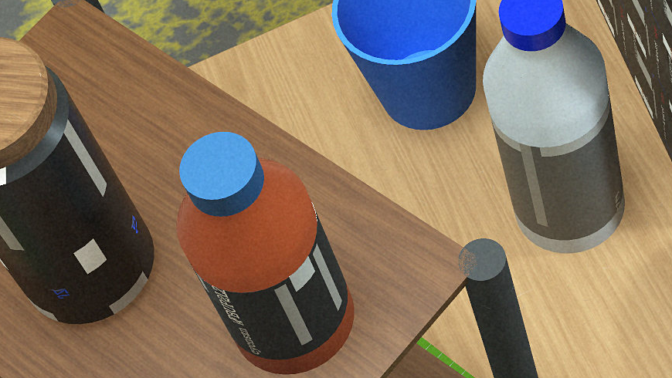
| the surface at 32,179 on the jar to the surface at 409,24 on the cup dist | 39 cm |
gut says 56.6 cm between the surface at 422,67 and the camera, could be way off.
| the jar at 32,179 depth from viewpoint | 74.1 cm |
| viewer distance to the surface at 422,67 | 100.7 cm |
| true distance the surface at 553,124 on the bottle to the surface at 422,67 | 11.8 cm |
